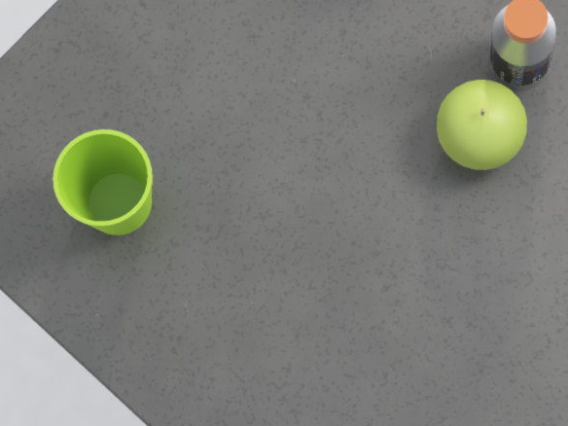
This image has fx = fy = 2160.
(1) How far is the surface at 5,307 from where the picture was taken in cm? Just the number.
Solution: 237
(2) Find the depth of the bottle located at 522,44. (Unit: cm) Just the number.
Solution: 149
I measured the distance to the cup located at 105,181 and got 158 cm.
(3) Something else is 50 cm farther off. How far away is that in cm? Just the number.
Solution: 208
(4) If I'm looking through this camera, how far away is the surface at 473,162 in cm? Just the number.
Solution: 153
